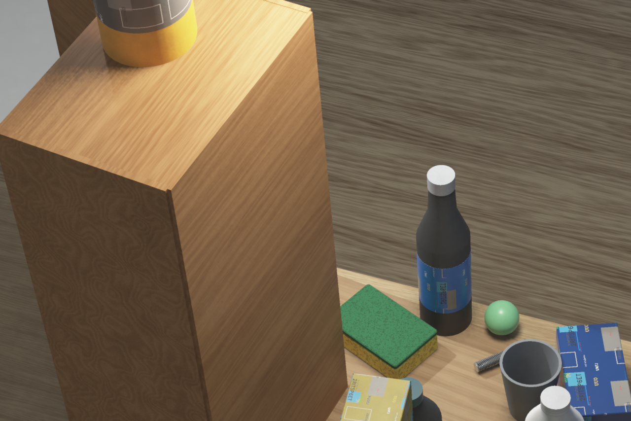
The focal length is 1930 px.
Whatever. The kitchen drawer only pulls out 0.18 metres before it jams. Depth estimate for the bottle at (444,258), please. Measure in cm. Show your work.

True size ≈ 5.9 cm
Edges: (416, 251), (470, 250)
Size in the image = √((470 − 416)² + (251 − 250)²) = 54 px
Distance from the camera = focal length × true size / size in the image = 1930 × 5.9 / 54 = 210.9 cm
